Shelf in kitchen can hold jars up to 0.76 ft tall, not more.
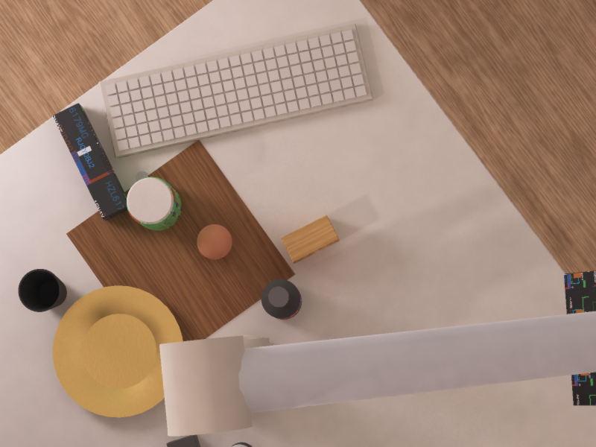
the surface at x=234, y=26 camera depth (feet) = 8.1
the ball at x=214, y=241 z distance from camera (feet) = 7.8
